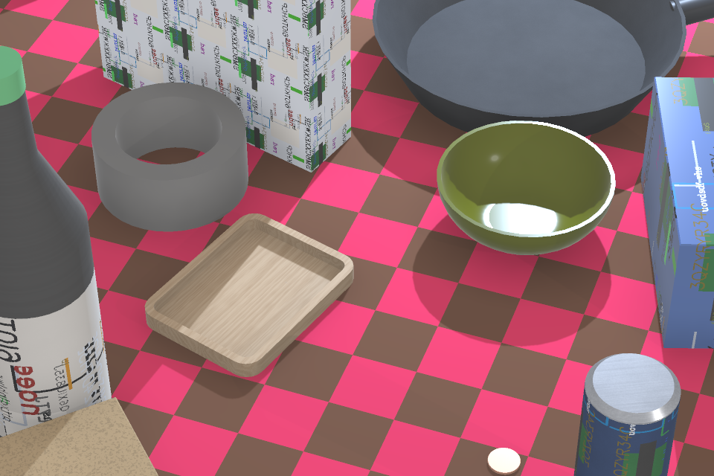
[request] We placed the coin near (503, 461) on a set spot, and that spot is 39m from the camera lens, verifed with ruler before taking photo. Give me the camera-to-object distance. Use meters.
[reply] I think there's been a mix-up: it looks like 1.171m, not 39m.
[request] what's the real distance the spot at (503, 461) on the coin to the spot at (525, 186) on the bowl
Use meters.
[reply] About 0.259m.
